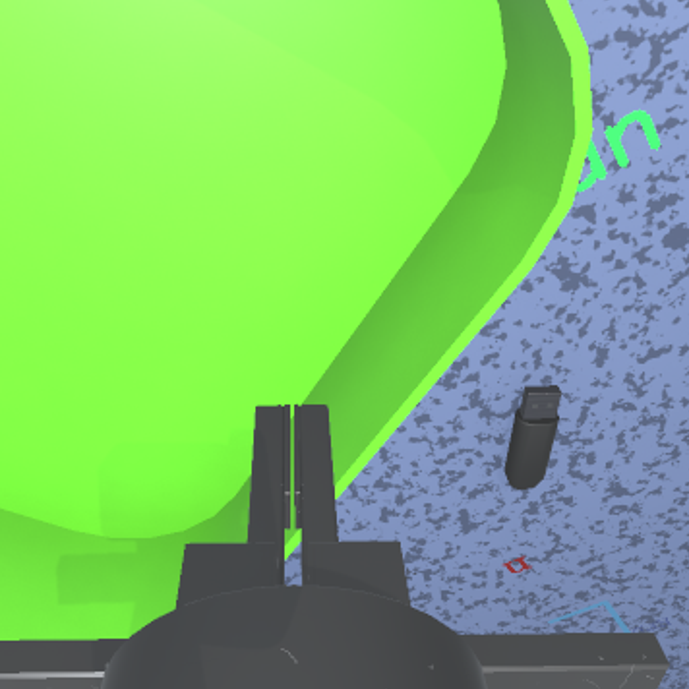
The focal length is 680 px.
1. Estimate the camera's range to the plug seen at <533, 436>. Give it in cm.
25.4
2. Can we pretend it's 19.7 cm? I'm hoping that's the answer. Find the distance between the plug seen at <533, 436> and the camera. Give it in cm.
25.4
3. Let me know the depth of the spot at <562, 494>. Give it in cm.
29.1
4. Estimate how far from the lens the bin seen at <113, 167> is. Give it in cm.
18.6
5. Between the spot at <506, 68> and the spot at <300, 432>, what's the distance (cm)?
11
